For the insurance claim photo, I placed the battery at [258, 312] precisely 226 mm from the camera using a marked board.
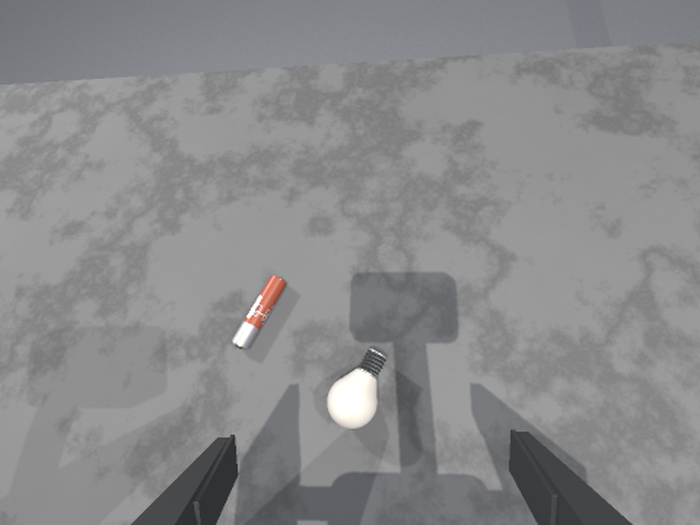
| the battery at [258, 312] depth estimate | 226 mm |
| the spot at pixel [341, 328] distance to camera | 225 mm |
